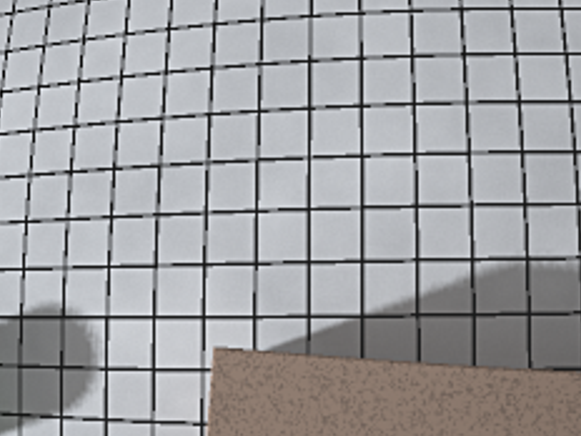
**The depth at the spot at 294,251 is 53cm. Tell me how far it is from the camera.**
53cm

